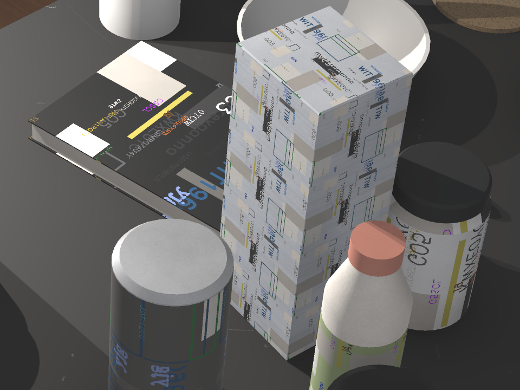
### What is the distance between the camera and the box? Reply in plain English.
36 inches, roughly.

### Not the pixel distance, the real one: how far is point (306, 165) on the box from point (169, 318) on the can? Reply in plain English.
They're about 4 inches apart.

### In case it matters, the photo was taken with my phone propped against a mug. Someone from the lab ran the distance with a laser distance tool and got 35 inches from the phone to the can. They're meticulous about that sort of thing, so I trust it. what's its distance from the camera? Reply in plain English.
The camera is 35 inches from the can.

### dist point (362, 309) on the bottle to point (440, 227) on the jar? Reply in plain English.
I get 4 inches.

